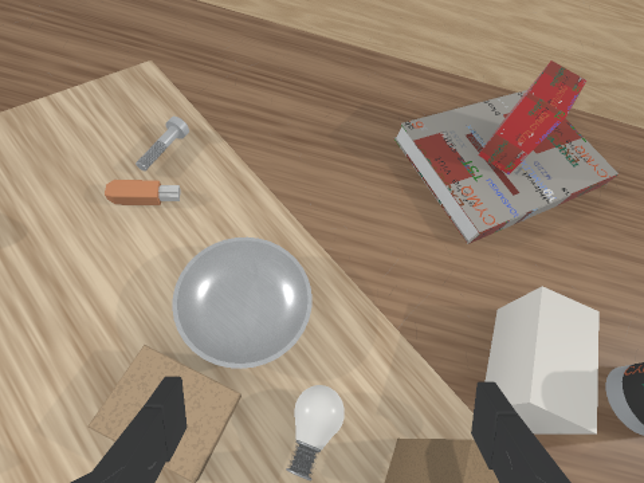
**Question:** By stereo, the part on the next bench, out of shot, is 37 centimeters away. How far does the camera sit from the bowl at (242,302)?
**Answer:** Around 27.2 centimeters.

